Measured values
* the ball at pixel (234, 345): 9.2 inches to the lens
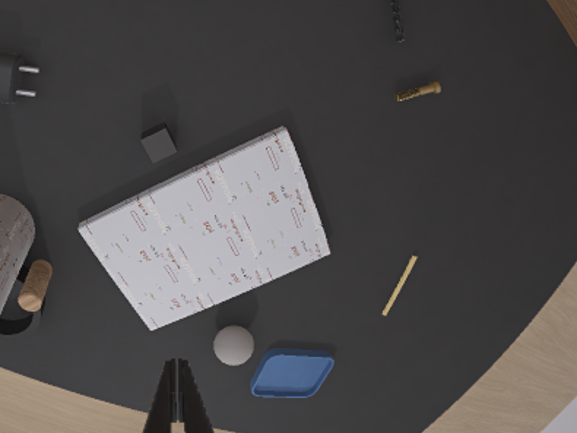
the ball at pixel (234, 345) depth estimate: 9.2 inches
